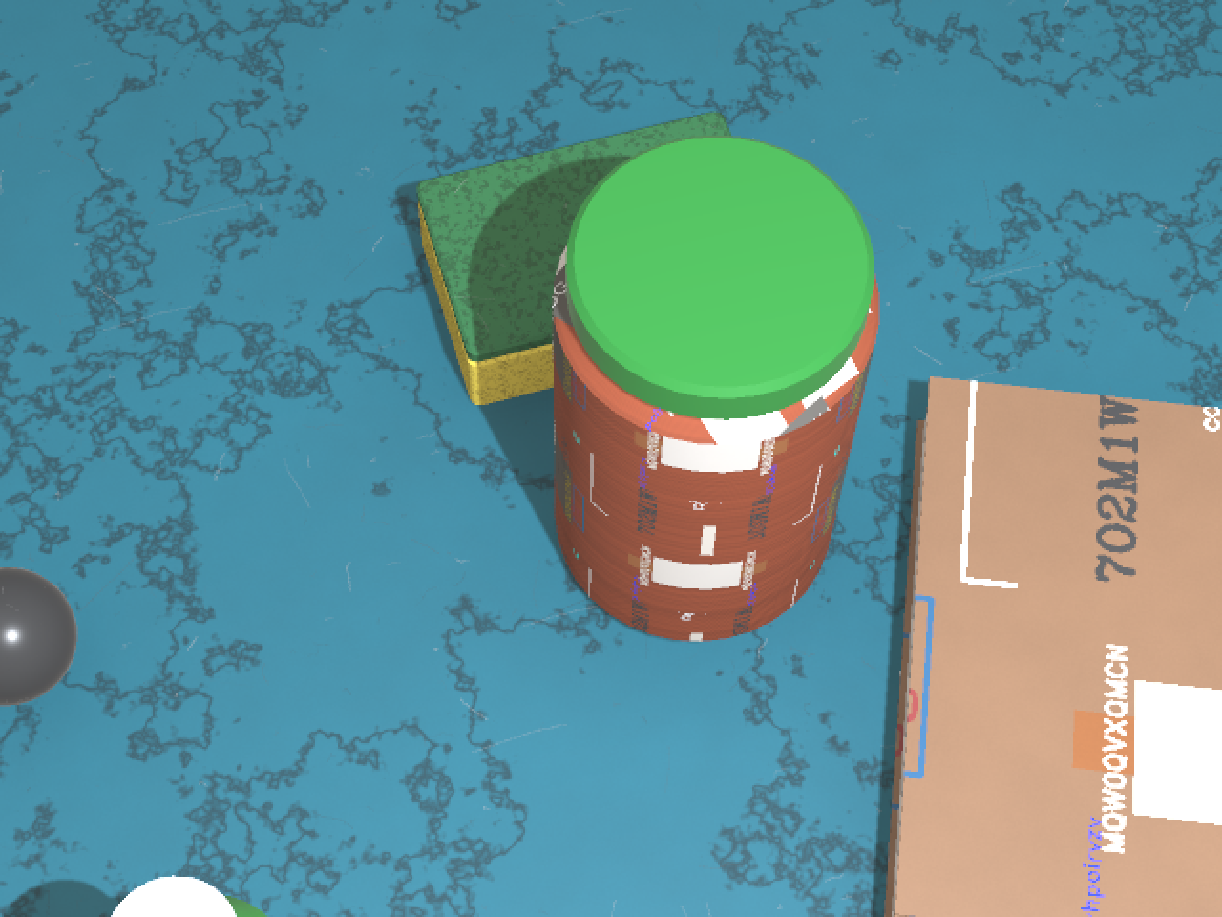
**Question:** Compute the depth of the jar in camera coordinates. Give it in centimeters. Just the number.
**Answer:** 57.1

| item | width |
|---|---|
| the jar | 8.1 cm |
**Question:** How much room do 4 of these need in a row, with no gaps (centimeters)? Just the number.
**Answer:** 32.4

